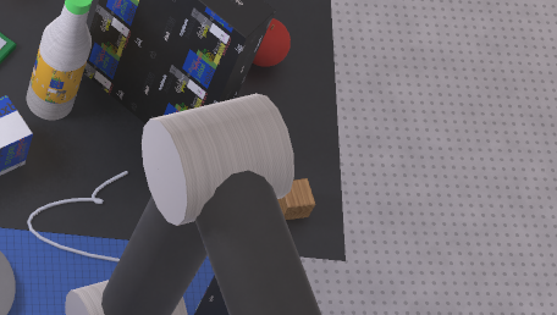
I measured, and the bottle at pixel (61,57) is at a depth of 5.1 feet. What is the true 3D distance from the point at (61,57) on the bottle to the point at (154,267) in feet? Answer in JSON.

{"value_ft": 1}

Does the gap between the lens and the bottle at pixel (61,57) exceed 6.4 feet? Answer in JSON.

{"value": false}

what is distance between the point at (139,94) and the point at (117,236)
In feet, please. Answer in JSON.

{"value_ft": 0.4}

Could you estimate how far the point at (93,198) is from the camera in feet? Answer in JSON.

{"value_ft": 5.3}

